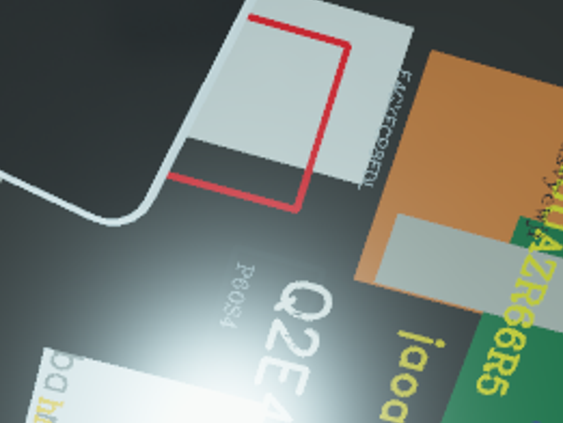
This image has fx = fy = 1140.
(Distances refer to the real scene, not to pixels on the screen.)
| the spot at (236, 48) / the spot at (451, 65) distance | 5 cm. |
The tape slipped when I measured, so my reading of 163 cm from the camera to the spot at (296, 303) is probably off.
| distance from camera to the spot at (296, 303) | 25 cm. |
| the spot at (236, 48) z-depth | 23 cm. |
